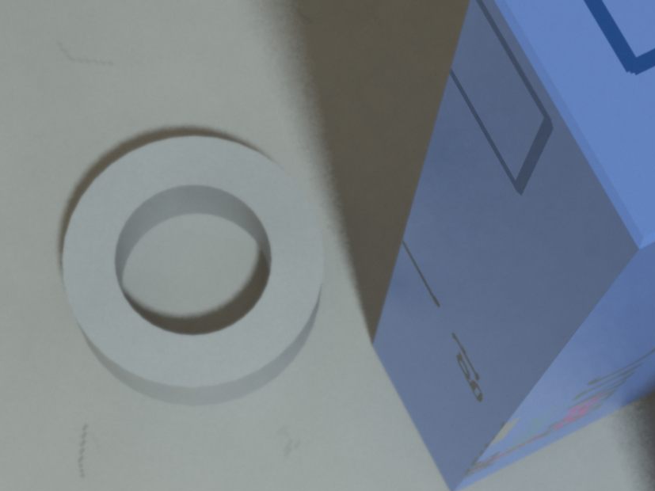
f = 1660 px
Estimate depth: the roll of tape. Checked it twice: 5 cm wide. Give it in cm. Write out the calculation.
Physical size ~ 5.0 cm (from the question)
Edge pixels: (62, 271), (322, 271)
Size in pixels = 322 - 62 = 260 px
Depth = focal length * physical size / size in pixels = 1660 * 5.0 / 260 = 31.9 cm
